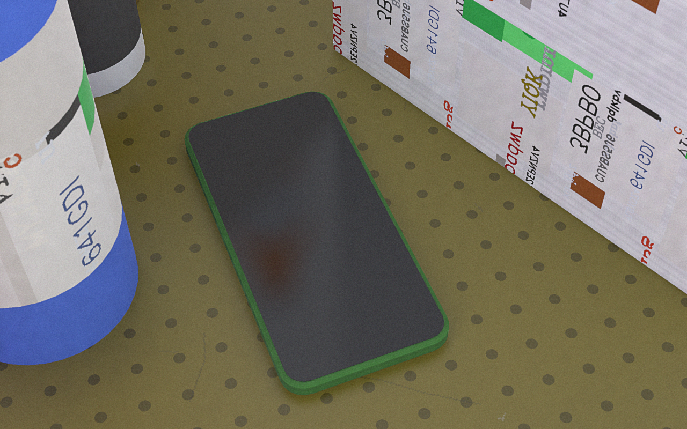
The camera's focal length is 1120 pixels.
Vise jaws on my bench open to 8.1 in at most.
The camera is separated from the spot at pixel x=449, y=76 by 18.6 in.
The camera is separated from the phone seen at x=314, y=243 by 17.7 in.
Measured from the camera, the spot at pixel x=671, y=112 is 15.3 in away.
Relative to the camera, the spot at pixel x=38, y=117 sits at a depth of 13.2 in.
